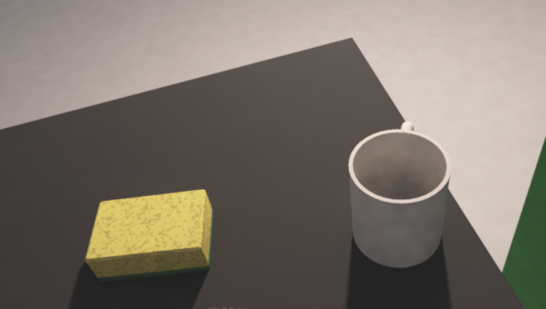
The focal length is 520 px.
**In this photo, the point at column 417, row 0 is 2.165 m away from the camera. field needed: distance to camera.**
2.165 m

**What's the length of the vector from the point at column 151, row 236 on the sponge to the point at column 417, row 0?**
approx. 1.993 m

